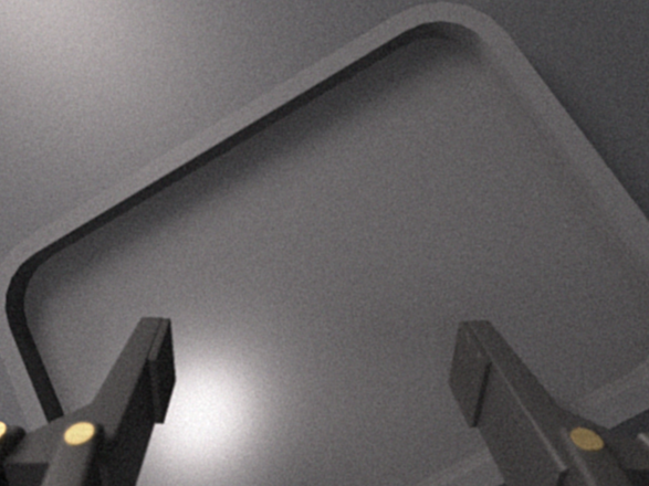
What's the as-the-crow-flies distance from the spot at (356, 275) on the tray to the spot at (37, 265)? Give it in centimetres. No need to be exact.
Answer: 10 centimetres.
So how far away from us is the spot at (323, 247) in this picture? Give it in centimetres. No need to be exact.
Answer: 14 centimetres.
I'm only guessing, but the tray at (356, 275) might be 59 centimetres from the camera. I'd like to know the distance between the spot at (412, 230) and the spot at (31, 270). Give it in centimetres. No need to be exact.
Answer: 12 centimetres.
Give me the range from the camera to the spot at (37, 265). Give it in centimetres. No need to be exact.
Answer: 15 centimetres.
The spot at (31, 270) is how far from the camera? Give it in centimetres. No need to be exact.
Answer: 15 centimetres.
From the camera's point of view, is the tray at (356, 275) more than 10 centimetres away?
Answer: Yes.
